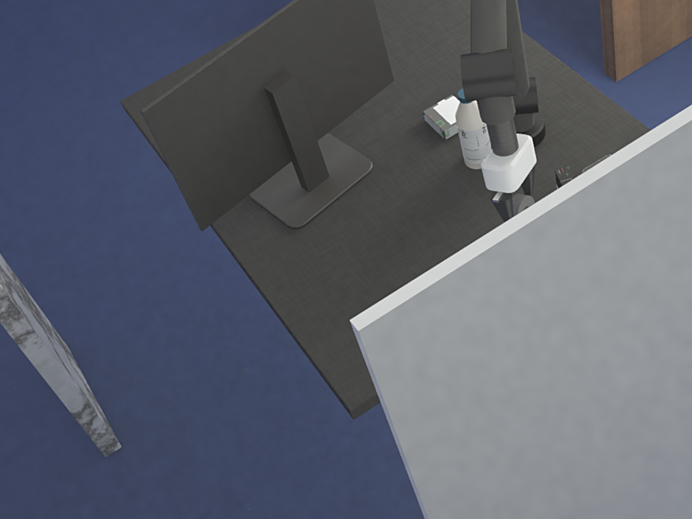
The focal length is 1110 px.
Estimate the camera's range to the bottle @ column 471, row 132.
6.8 feet.
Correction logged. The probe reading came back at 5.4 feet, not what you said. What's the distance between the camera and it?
5.4 feet.
